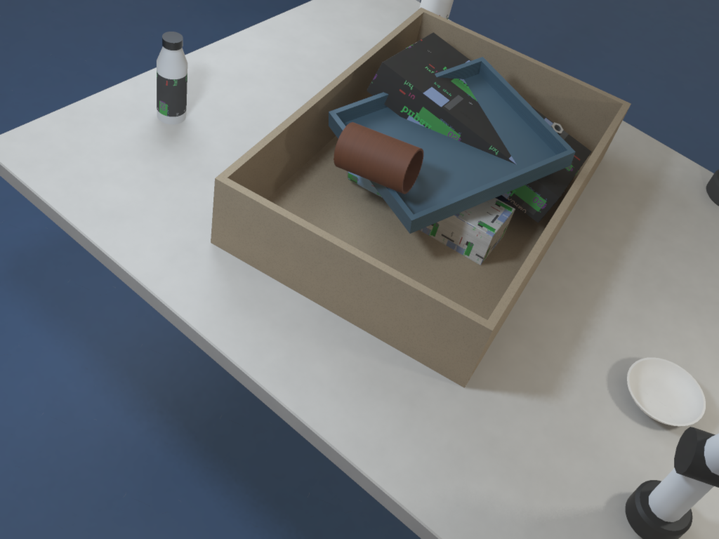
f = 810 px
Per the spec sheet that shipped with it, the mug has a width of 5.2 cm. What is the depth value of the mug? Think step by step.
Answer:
True span ~ 5.2 cm, as given
Edge pixels: (369, 179), (386, 135)
Apparent span = sqrt((386 - 369)**2 + (179 - 135)**2) = 47 px
Distance = focal length * true span / apparent span = 810 * 5.2 / 47 = 89.6 cm
